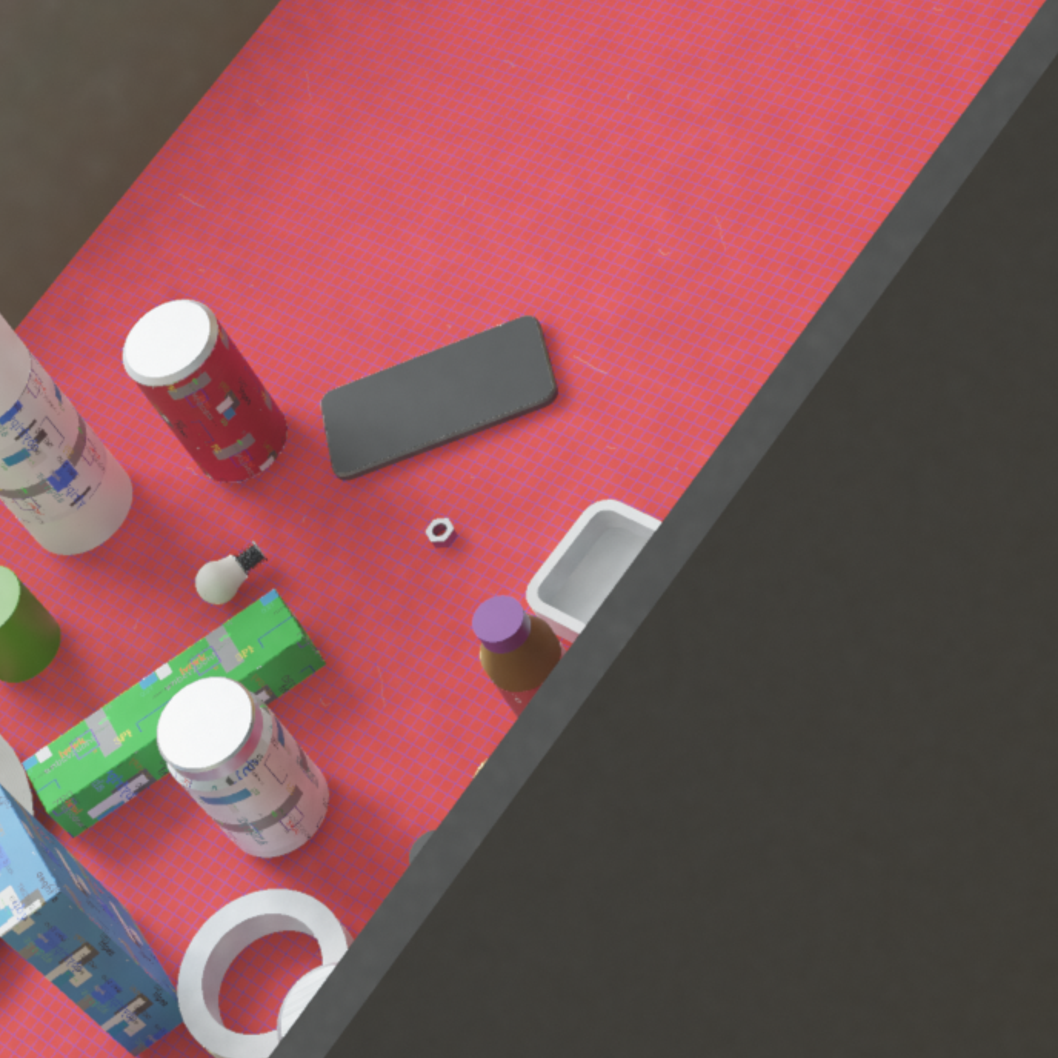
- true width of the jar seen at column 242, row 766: 0.07 m
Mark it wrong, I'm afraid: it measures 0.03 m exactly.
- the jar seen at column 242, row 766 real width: 0.03 m
